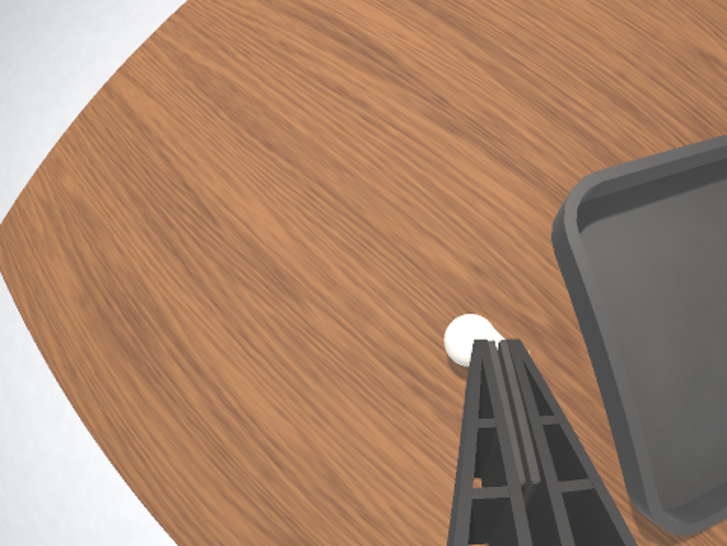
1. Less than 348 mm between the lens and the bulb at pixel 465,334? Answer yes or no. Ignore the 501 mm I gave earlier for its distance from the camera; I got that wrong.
yes
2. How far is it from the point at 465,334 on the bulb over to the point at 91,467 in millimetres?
1406 mm
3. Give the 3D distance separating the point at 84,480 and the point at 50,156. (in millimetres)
1224 mm
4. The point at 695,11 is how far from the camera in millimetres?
303 mm
